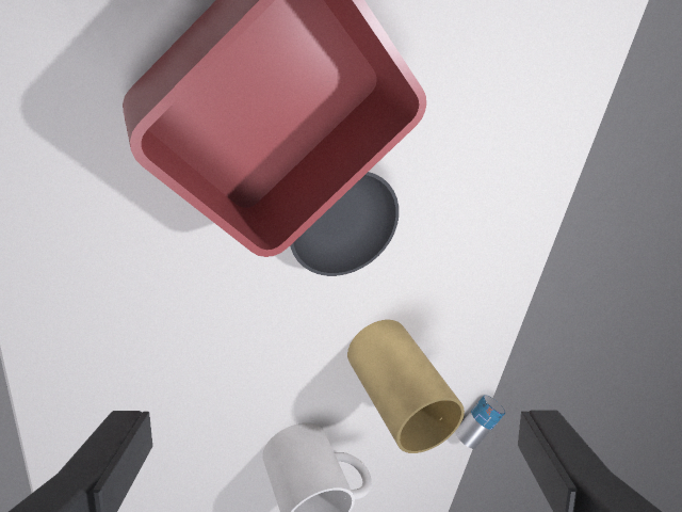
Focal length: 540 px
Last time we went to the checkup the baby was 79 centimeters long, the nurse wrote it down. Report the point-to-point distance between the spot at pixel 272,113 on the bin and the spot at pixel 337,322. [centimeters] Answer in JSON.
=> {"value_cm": 21.8}
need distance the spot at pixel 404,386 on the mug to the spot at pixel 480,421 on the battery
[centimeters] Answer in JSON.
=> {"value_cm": 24.3}
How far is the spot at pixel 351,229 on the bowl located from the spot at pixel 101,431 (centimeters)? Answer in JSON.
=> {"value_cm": 33.7}
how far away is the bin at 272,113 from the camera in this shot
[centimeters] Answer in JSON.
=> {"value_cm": 38}
